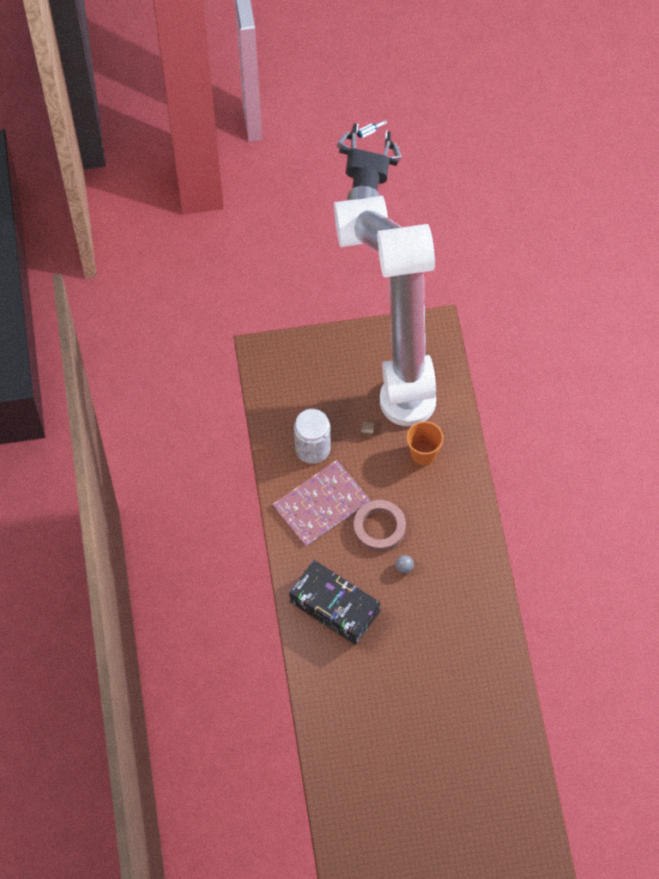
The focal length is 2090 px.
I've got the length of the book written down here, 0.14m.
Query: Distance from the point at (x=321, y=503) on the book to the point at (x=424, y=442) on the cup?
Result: Around 0.21m.
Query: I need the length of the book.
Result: 0.14m.
